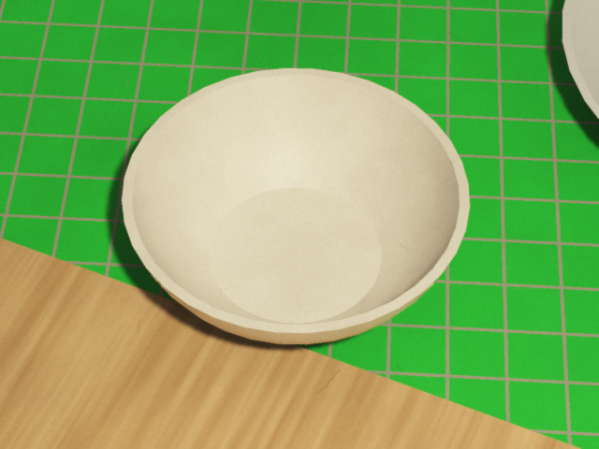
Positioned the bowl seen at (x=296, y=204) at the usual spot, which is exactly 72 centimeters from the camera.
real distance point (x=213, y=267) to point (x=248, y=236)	2.2 centimeters
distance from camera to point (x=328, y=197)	72.3 centimeters
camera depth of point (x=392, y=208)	71 centimeters
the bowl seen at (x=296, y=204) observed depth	72 centimeters
